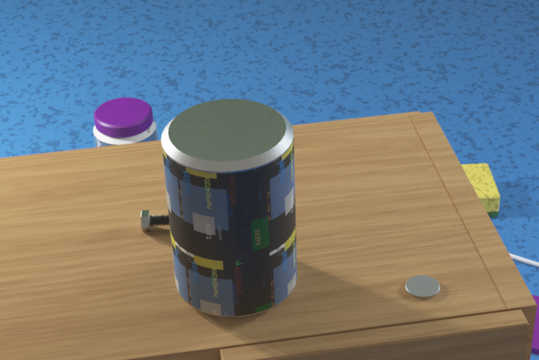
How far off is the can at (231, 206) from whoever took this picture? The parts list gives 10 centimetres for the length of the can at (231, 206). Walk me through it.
Actual size ≈ 10.0 cm (given)
Edge pixels: (226, 99), (232, 317)
Apparent size = √((232 - 226)² + (317 - 99)²) = 218 px
Focal length ≈ 1140 px
Distance from the camera = focal length · actual size / apparent size = 1140 · 10.0 / 218 = 52.3 cm
